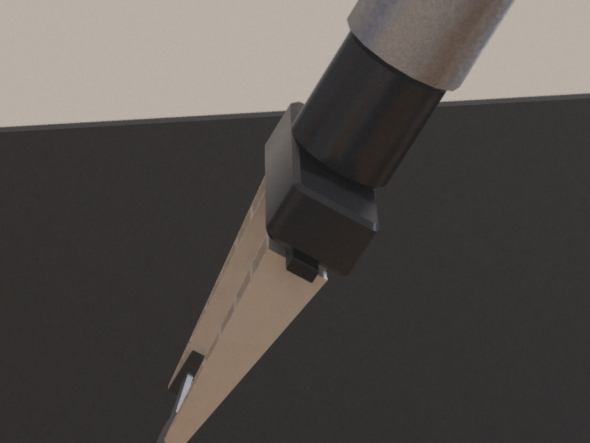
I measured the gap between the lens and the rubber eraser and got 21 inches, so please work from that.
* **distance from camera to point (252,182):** 56.1 inches
